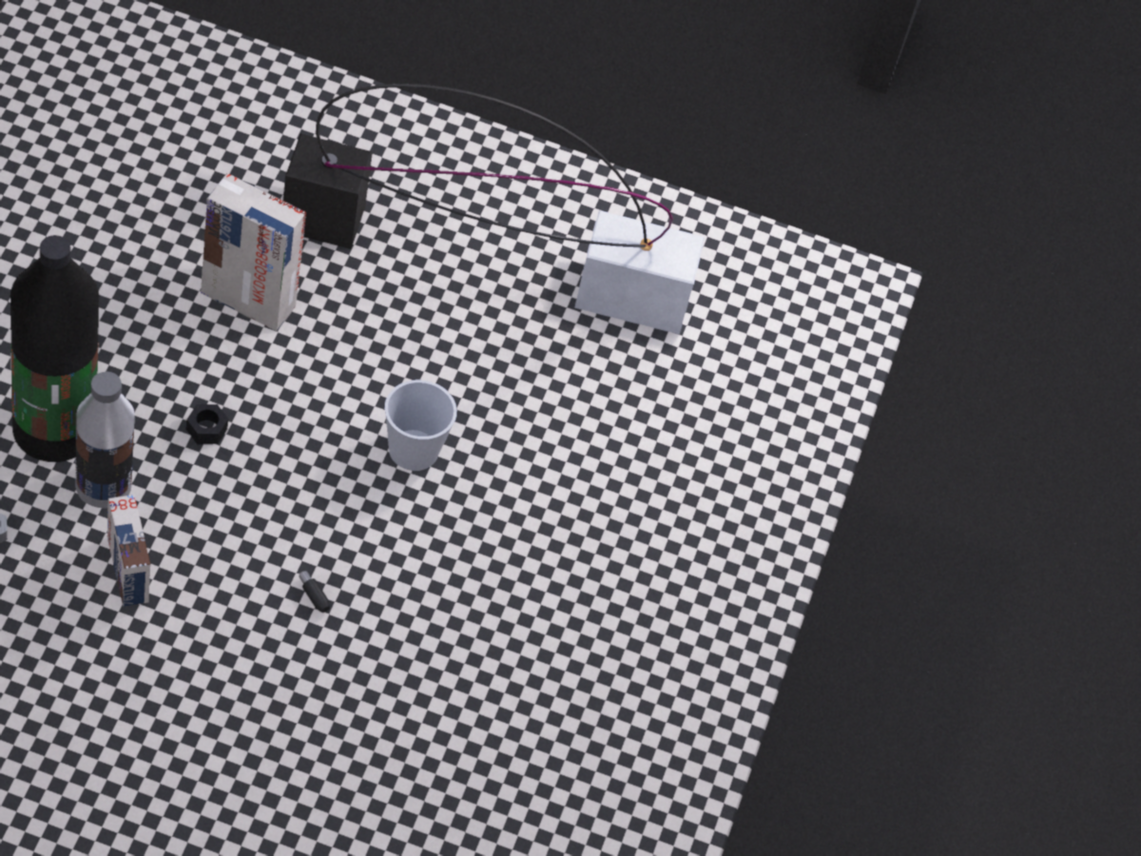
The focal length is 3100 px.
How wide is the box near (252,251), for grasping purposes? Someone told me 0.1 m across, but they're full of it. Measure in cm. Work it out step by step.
Distance ≈ 333.7 cm
Endpoints: (203, 246), (301, 257)
Size in pixels = √((301 - 203)² + (257 - 246)²) = 99 px
Real size = distance · size in pixels / focal length = 333.7 · 99 / 3100 = 10.7 cm
